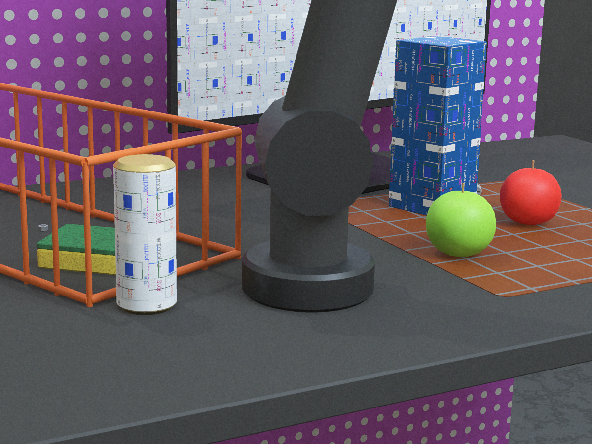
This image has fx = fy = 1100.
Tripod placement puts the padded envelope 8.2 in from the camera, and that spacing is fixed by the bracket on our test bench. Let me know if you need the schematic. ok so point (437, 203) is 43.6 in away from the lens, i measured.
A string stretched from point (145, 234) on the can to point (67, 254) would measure 6.2 in.
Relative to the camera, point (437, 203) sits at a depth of 43.6 in.
